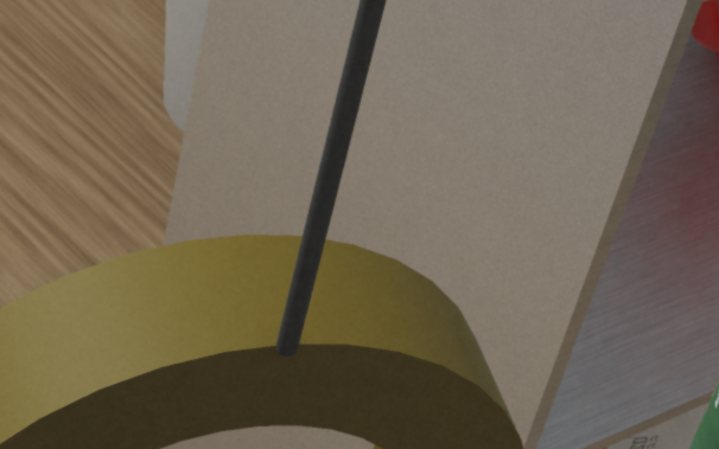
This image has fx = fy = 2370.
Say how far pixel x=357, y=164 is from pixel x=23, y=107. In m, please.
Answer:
0.327 m
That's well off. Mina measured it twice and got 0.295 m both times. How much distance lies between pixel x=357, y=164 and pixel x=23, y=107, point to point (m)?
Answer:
0.295 m
